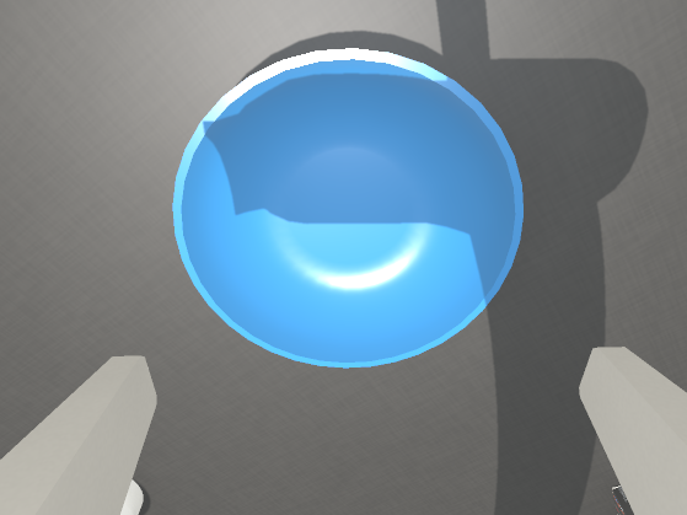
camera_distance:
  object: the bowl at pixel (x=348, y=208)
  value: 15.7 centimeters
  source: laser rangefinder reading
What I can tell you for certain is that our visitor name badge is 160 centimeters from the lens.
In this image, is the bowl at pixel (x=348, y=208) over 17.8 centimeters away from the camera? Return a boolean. false
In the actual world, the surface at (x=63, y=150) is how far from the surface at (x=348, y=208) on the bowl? around 9.1 centimeters
